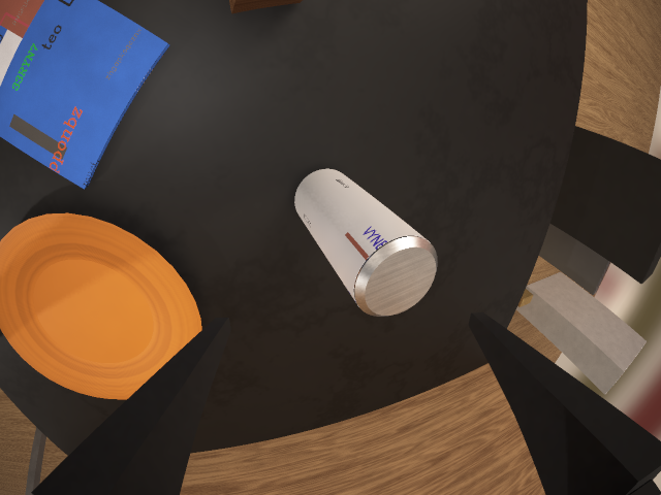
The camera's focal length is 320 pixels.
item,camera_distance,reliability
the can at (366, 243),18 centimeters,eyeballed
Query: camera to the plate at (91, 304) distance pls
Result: 23.7 centimeters
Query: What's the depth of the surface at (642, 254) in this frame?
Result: 69.2 centimeters
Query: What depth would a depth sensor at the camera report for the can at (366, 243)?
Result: 16.3 centimeters
